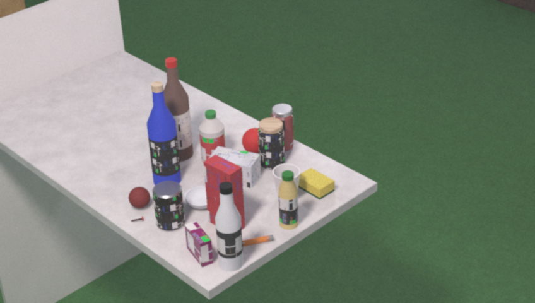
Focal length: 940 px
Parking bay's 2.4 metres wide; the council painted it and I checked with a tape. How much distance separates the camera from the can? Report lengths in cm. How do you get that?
Physical size: about 7.4 cm
Opposite edges: (153, 207), (183, 204)
Apparent size = sqrt((183 - 153)^2 + (207 - 204)^2) = 30 px
Distance from the camera = focal length * physical size / apparent size = 940 * 7.4 / 30 = 231.9 cm
